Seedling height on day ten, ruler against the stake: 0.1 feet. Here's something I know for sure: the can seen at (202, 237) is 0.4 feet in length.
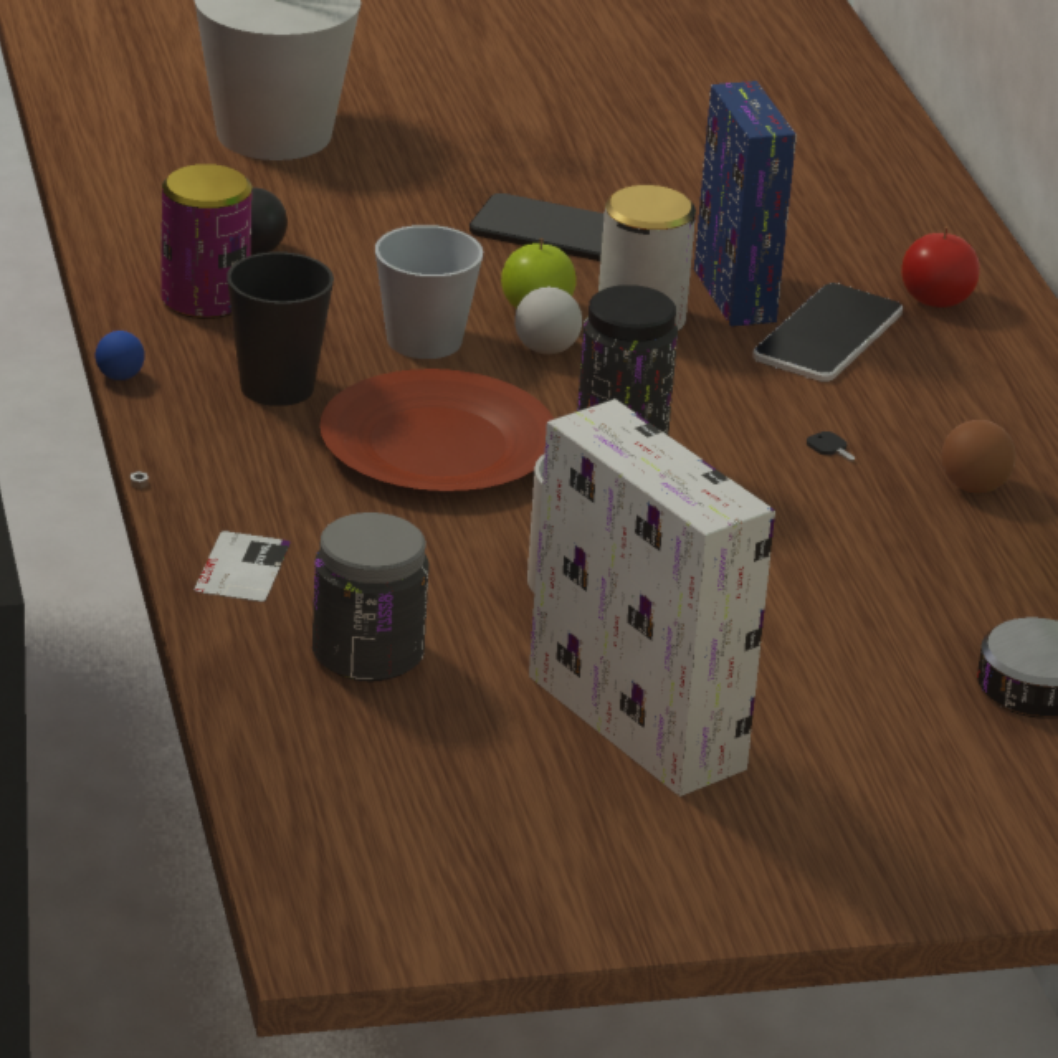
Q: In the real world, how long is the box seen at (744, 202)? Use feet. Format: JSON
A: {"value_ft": 0.6}
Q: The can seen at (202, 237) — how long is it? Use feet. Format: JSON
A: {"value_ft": 0.4}
